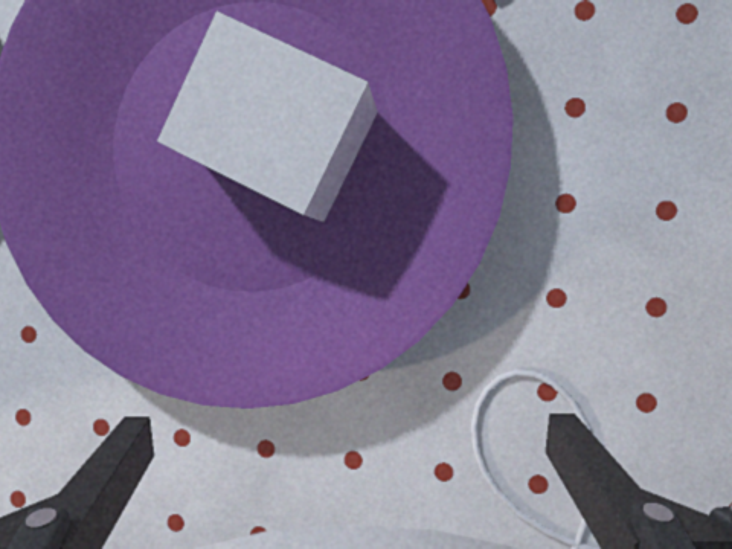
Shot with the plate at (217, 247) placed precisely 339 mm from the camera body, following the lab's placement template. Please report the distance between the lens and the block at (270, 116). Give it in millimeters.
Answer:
278
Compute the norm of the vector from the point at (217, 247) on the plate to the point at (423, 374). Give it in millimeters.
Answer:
143
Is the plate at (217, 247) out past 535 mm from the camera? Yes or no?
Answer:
no
